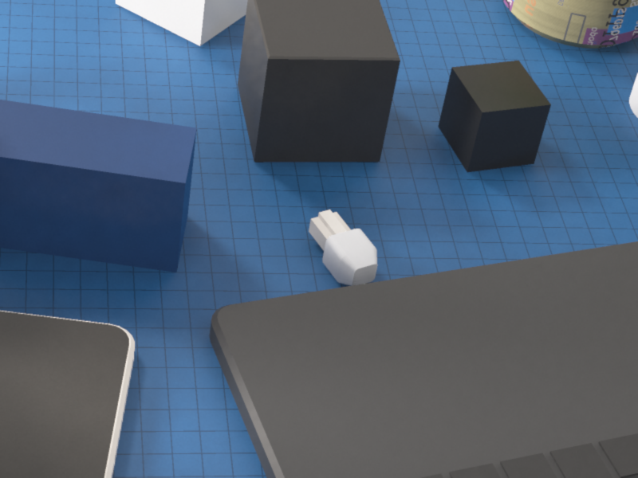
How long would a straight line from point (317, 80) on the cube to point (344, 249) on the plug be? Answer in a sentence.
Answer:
In the real scene, point (317, 80) on the cube and point (344, 249) on the plug are separated by 75 millimetres, point to point.
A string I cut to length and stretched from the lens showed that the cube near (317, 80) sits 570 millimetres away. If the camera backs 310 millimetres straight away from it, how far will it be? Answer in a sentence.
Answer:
That would be 880 millimetres.
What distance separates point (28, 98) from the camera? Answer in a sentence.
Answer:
Seen from the camera, point (28, 98) lies at a depth of 604 millimetres.
